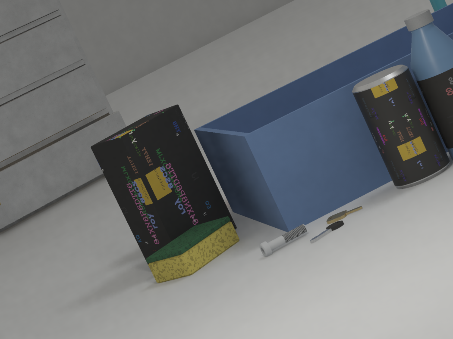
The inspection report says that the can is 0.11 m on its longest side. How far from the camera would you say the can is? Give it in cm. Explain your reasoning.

Actual span ~ 11.0 cm (your figure)
Edge pixels: (377, 73), (426, 181)
Span in the image = sqrt((426 - 377)**2 + (181 - 73)**2) = 119 px
Focal length ~ 1470 px
Depth = focal length * actual span / span in the image = 1470 * 11.0 / 119 = 135.9 cm
